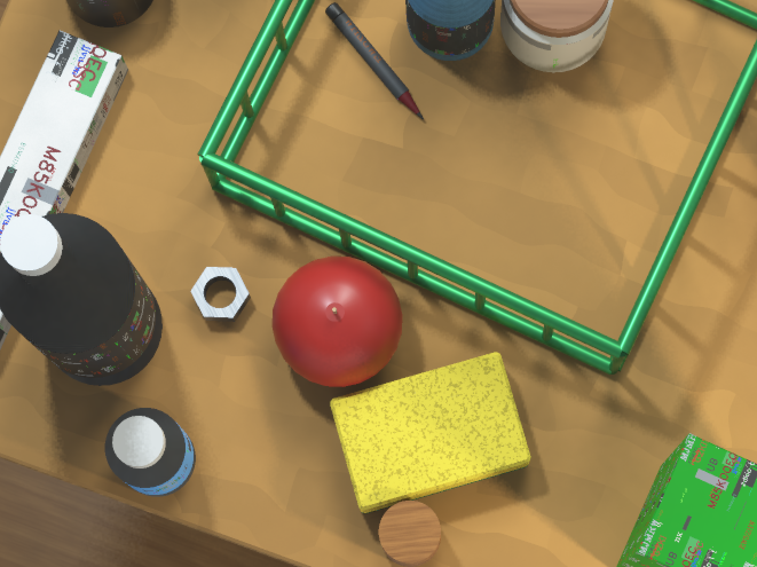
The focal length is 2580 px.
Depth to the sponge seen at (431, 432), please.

approximately 1.61 meters

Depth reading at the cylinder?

approximately 1.58 meters

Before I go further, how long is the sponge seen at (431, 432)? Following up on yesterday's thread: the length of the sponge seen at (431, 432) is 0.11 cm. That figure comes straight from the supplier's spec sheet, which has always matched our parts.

That 0.11 cm doesn't fit this picture. I'd estimate 0.11 meters.

